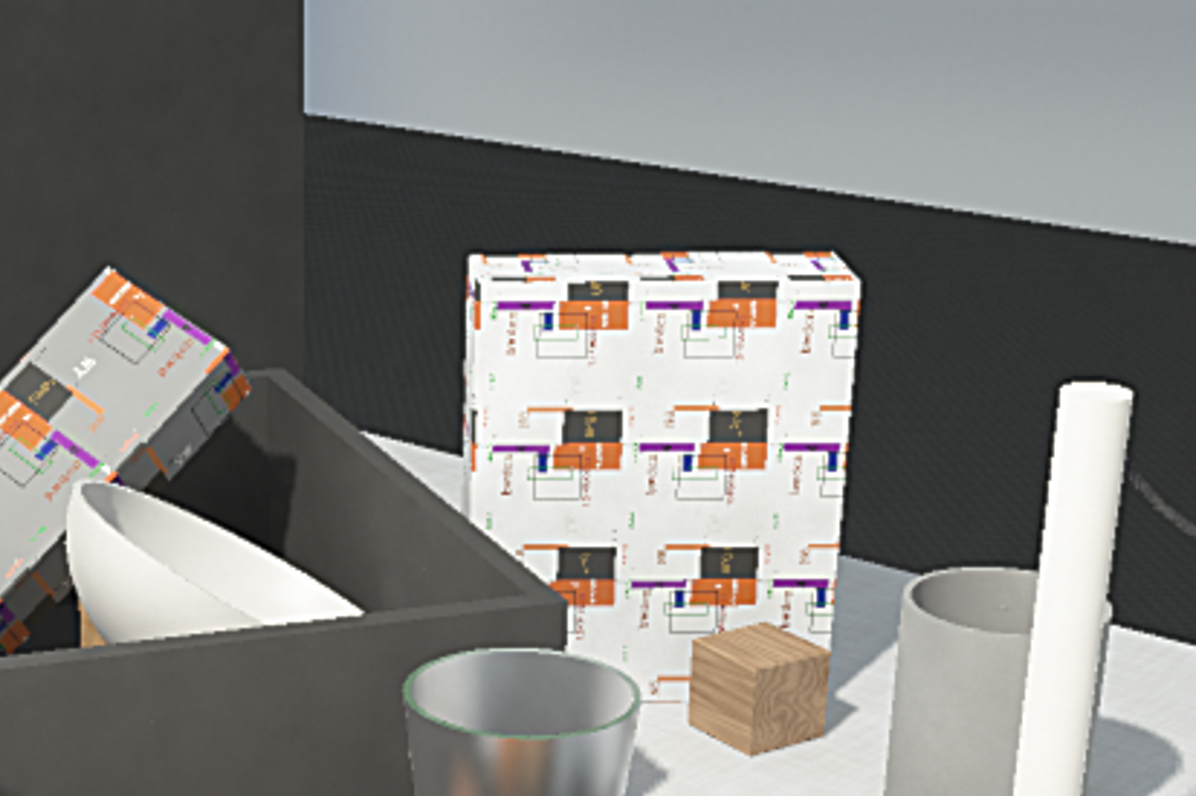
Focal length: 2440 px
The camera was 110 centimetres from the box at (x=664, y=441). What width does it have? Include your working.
Depth = 110.0 cm (as stated)
Edges: (464, 477), (841, 477)
Size in pixels = 841 - 464 = 377 px
Physical size = depth * size in pixels / focal length = 110.0 * 377 / 2440 = 17.0 cm
